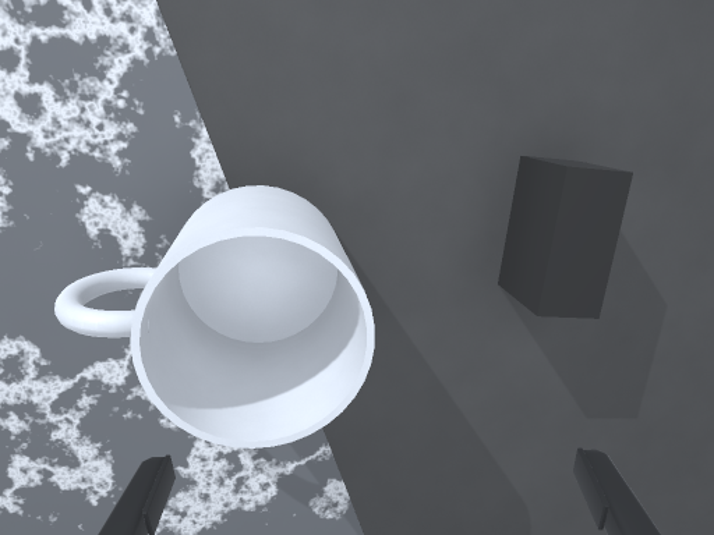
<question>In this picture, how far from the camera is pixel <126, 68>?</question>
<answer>Approximately 0.256 meters.</answer>
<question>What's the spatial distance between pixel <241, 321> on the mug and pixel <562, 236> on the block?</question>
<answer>Approximately 0.166 meters.</answer>
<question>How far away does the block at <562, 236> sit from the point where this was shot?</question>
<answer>Approximately 0.26 meters.</answer>
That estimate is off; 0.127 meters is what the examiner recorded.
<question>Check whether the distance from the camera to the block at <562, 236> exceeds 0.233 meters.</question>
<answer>No.</answer>
